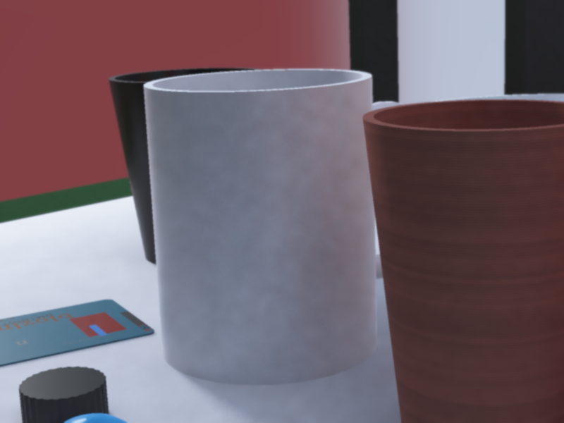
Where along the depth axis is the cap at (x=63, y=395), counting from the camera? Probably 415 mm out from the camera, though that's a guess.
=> 312 mm
